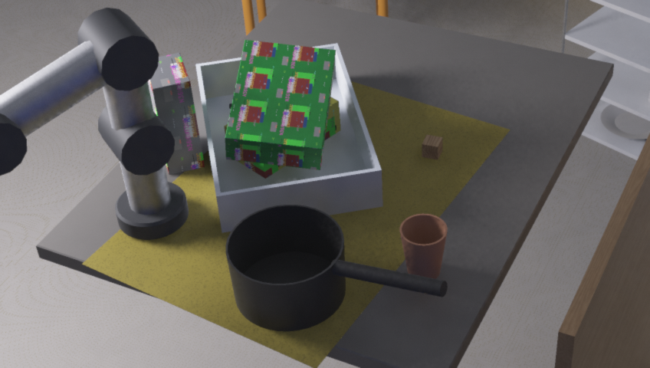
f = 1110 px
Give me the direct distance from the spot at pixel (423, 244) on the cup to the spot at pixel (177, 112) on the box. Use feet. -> 1.6
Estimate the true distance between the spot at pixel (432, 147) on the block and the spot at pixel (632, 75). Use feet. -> 4.9
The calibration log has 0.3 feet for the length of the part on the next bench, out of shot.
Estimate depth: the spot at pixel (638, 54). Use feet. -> 9.7
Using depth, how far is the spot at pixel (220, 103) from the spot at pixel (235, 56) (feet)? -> 0.5
